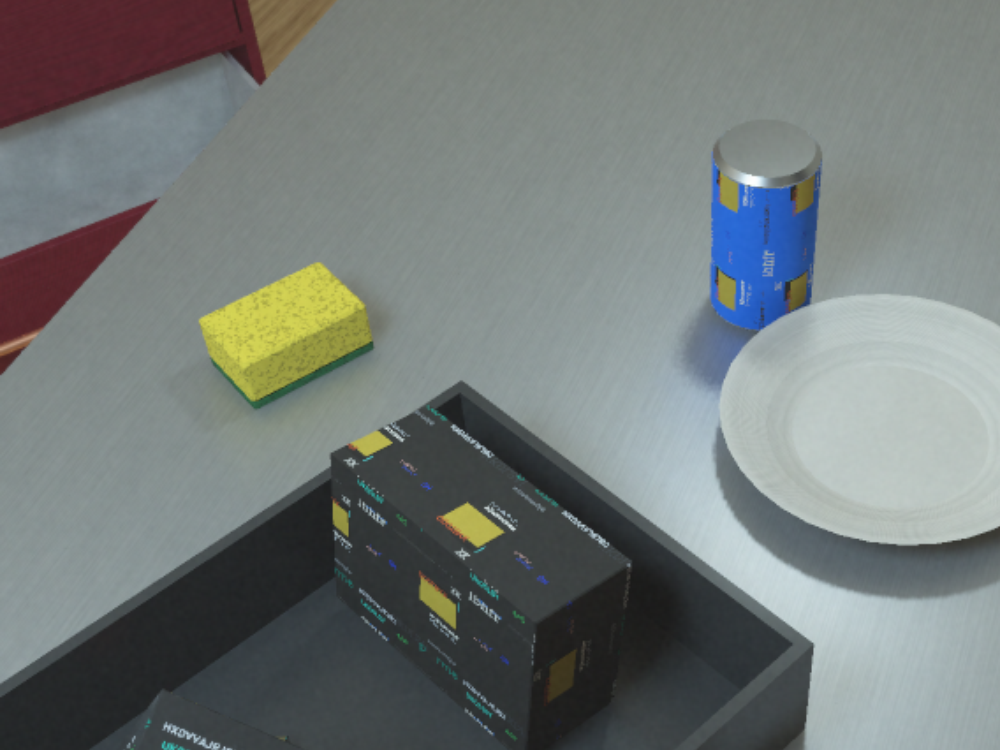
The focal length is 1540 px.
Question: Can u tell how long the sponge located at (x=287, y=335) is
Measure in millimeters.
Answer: About 95 mm

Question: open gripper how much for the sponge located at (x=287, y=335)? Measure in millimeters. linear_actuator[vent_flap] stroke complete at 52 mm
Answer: About 64 mm

